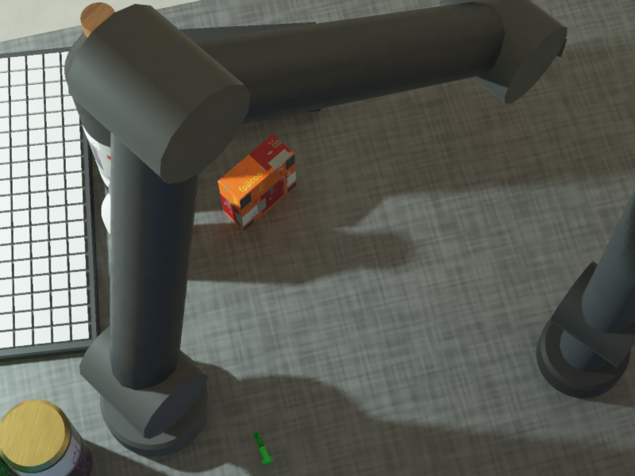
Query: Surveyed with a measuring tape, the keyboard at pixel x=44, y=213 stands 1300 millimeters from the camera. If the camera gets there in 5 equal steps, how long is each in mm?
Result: 260 millimeters.
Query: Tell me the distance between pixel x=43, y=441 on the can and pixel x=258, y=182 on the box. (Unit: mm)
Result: 334 millimeters.
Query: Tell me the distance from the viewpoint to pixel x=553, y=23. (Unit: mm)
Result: 1007 millimeters.
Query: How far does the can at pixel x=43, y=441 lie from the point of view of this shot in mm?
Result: 1096 millimeters.
